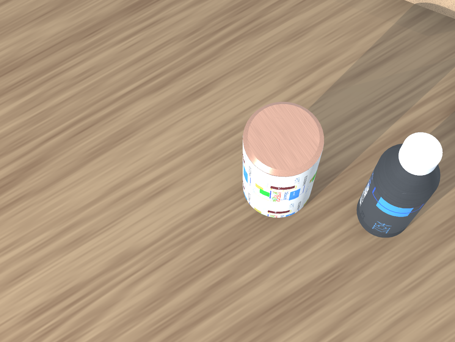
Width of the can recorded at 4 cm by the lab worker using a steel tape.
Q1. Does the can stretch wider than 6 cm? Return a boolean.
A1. false

